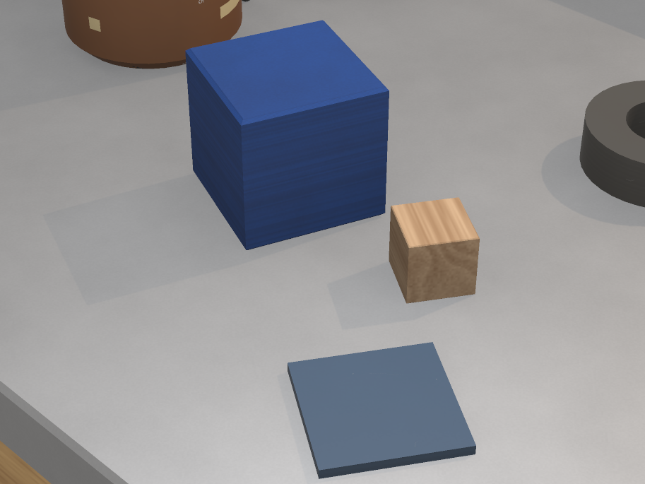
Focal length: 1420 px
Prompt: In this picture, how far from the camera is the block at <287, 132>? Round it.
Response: 49cm

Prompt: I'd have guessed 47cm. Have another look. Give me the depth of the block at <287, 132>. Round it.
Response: 49cm

